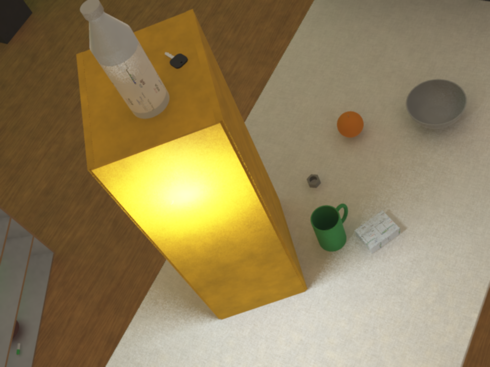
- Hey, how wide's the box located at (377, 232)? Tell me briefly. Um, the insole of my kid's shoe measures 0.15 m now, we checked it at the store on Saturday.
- Width-wise, the box located at (377, 232) comes in at 0.09 m.
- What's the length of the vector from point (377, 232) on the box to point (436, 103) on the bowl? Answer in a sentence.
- The straight-line distance between point (377, 232) on the box and point (436, 103) on the bowl is 0.43 m.
